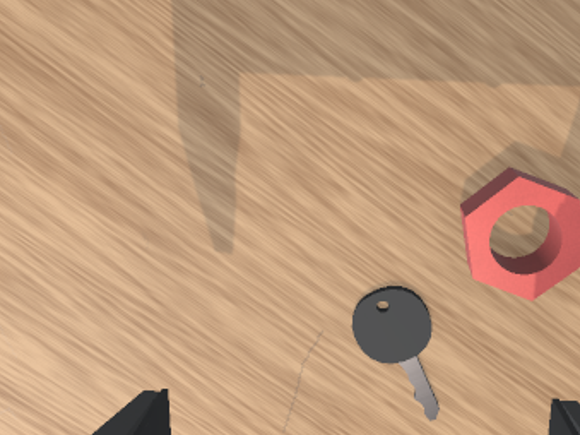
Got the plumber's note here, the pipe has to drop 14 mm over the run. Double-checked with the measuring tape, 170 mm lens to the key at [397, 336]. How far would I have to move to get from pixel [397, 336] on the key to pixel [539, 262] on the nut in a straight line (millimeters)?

It comes to 40 mm.

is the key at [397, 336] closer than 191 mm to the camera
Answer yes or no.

Yes

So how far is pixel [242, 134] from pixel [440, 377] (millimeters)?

It comes to 81 mm.

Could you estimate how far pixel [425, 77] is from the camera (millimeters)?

That's 157 mm.

